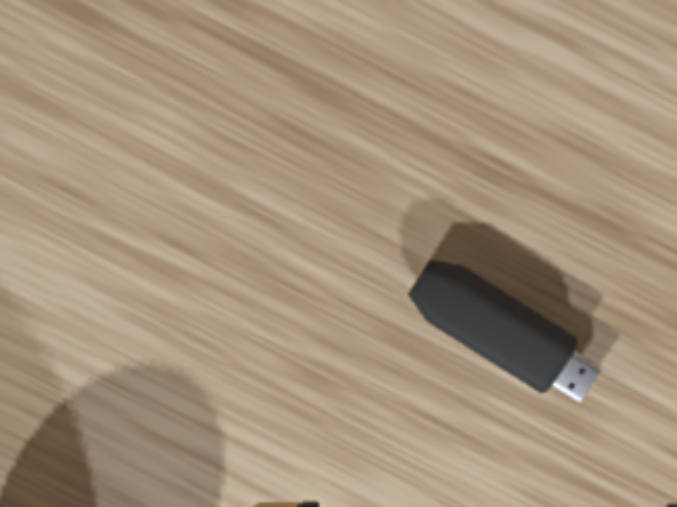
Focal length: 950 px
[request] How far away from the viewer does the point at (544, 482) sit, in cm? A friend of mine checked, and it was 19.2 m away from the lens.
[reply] About 19.2 cm, going by the photo. Is 19.2 m a typo?
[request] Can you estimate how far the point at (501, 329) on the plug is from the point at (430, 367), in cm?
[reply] The distance is about 2 cm.
